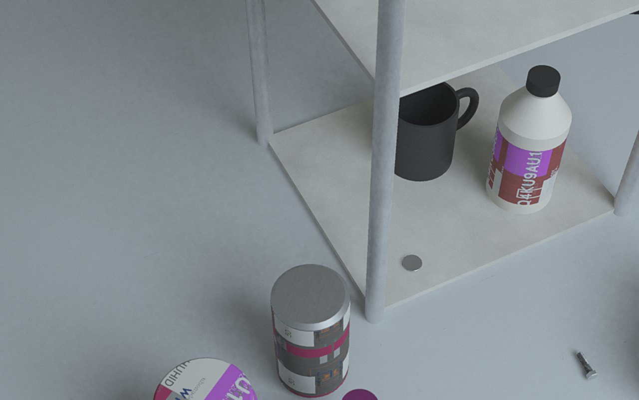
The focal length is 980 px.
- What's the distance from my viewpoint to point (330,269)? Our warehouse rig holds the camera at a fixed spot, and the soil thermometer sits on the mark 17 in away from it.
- 33 in
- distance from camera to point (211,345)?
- 36 in
